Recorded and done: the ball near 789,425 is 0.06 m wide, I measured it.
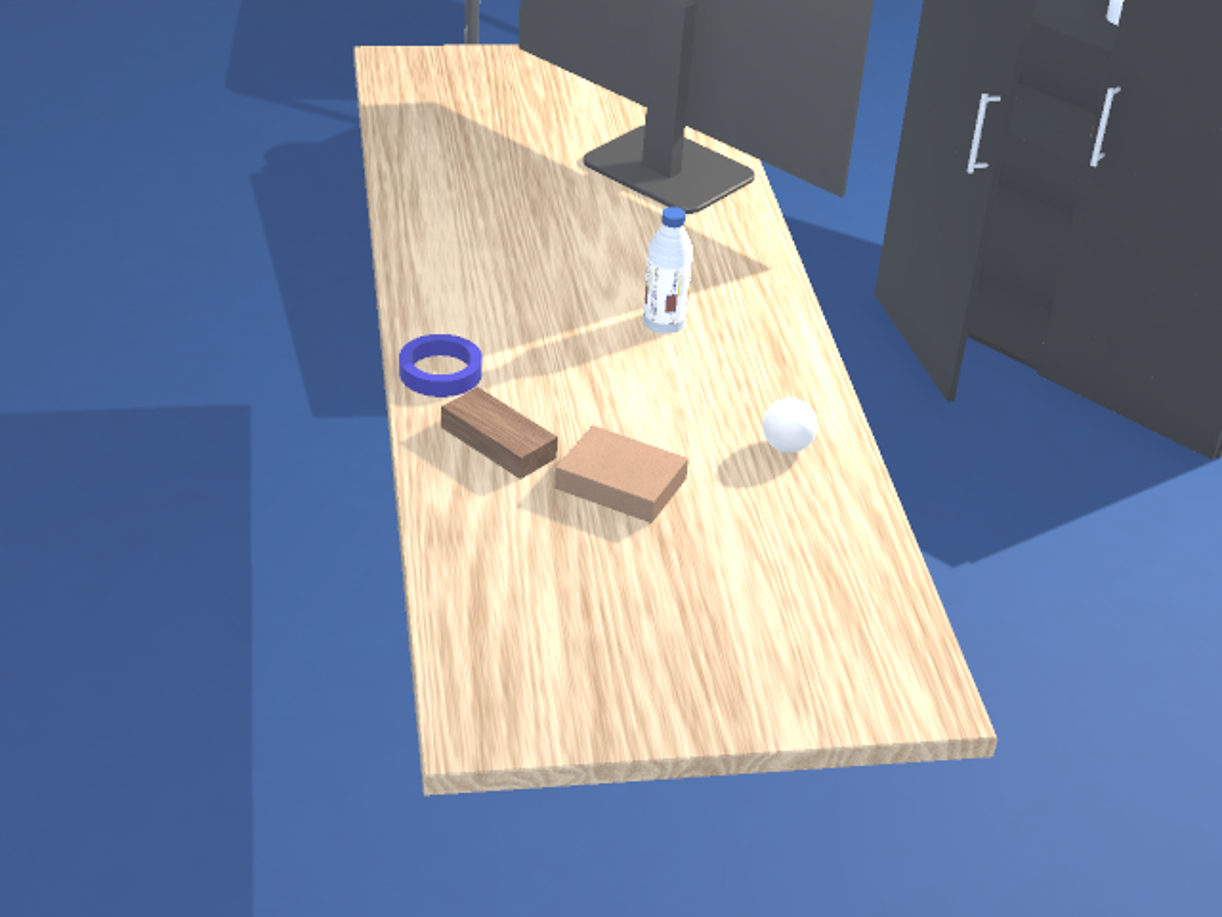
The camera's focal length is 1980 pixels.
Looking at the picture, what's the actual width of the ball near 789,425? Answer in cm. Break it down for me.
Real size = 6.0 cm, as given
There's nothing to calculate: the width is 6.0 cm.
